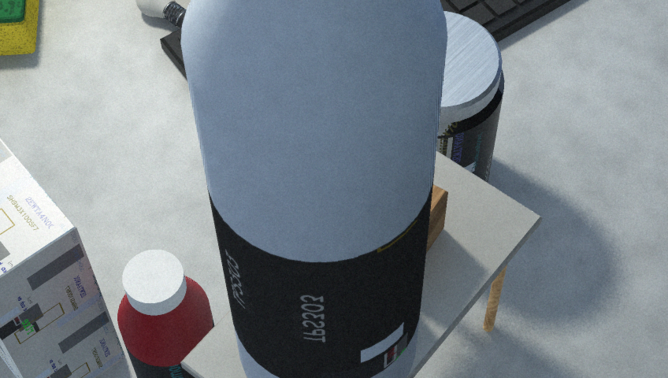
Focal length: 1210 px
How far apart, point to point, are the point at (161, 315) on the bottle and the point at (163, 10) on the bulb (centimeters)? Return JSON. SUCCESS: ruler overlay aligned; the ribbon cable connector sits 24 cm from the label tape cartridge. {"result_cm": 30.4}
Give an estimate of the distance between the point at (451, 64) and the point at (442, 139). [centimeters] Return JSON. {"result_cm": 4.2}
